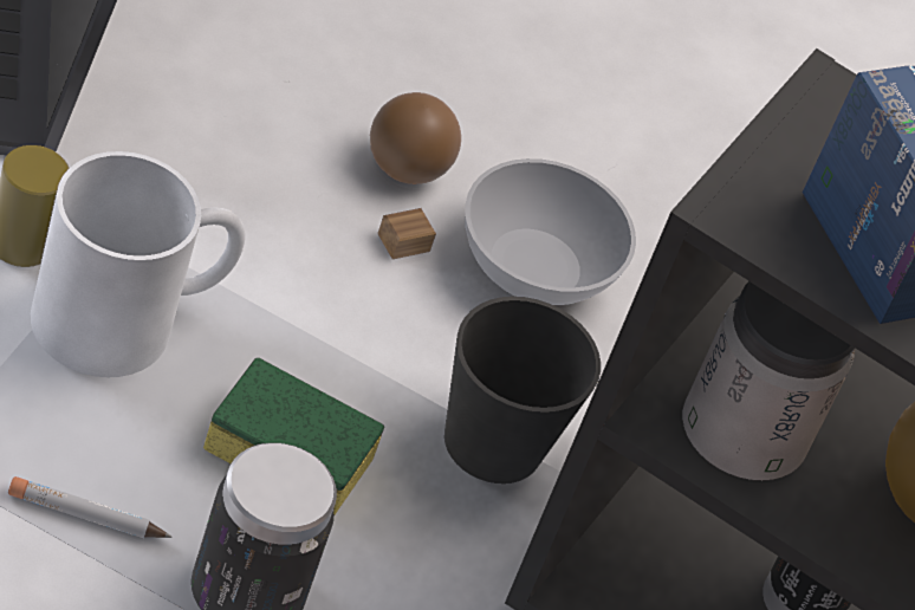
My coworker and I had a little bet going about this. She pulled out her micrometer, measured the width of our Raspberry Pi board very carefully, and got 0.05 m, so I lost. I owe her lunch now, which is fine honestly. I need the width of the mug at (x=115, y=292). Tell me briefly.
The physical width of the mug at (x=115, y=292) comes out to 0.09 m.
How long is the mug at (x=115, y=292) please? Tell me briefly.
The true length of the mug at (x=115, y=292), not its pixel size, is 0.13 m.
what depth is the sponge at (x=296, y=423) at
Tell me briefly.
Seen from the camera, the sponge at (x=296, y=423) lies at a depth of 1.91 m.
